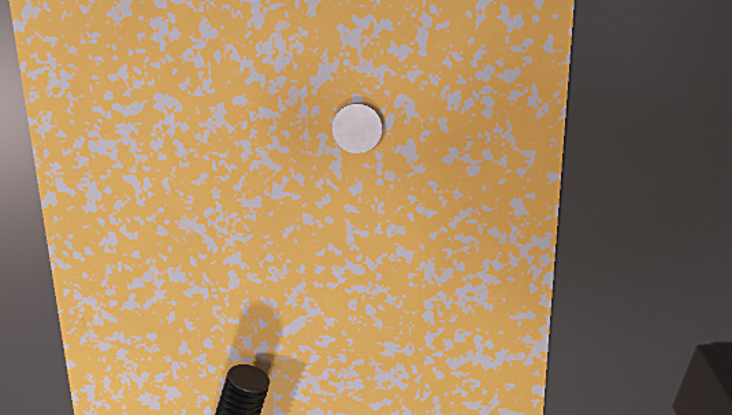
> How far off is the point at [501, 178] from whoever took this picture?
Approximately 0.298 meters
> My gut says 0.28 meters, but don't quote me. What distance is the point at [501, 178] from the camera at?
Approximately 0.298 meters
